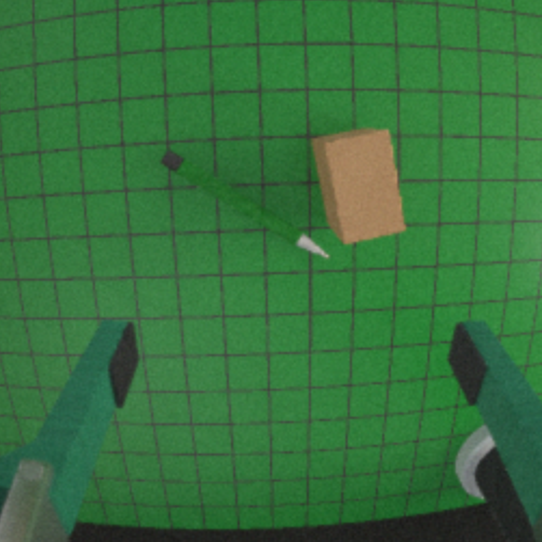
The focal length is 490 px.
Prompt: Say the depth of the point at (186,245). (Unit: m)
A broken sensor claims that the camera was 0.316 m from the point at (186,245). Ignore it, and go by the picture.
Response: Depth: 0.364 m.

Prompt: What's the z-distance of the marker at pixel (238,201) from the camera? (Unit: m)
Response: Roughly 0.344 m.

